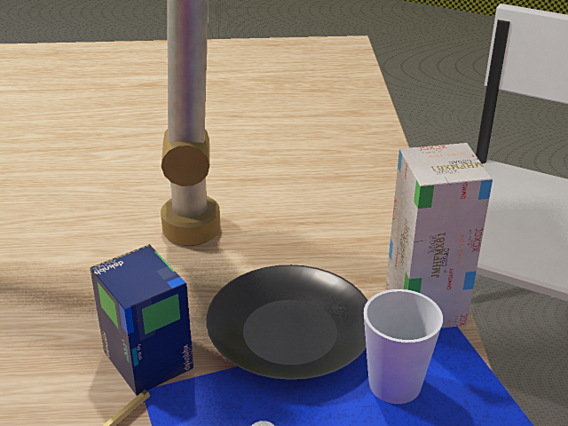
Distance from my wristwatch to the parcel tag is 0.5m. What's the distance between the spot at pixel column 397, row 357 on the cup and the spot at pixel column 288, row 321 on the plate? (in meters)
0.17m
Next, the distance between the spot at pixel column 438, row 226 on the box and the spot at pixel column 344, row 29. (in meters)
3.164m
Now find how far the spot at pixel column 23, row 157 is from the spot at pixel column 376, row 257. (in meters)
0.542m
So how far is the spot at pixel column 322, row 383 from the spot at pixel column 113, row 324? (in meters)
0.217m
